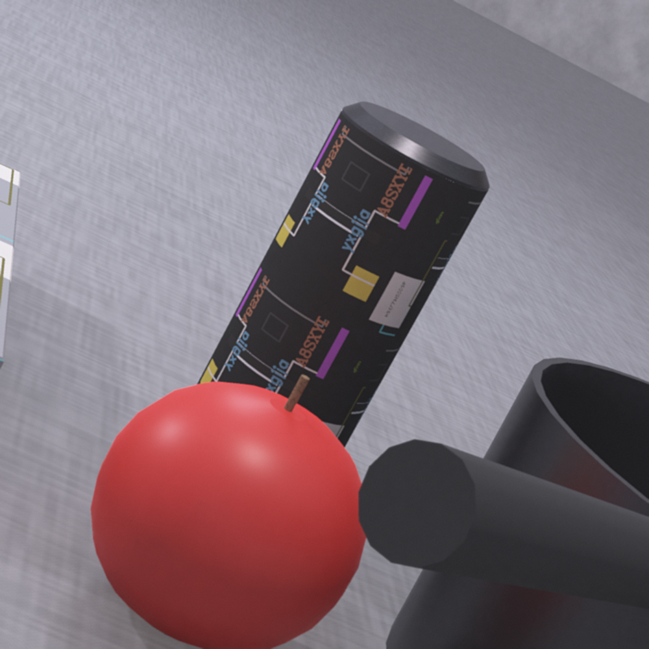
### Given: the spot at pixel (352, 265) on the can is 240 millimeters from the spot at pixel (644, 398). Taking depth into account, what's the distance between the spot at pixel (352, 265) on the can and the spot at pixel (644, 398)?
240 millimeters

